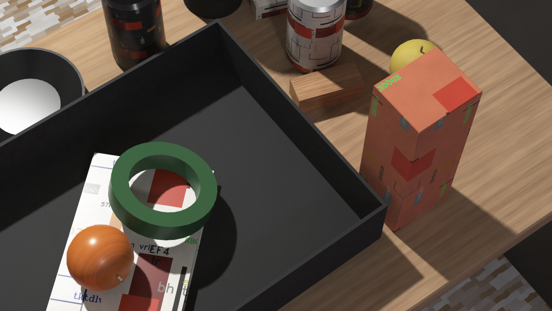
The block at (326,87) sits 115.3 cm from the camera.
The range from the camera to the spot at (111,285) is 99.7 cm.
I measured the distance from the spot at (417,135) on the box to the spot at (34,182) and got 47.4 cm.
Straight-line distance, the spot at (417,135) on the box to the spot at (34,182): 47.4 cm.
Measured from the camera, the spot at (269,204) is 117.1 cm away.
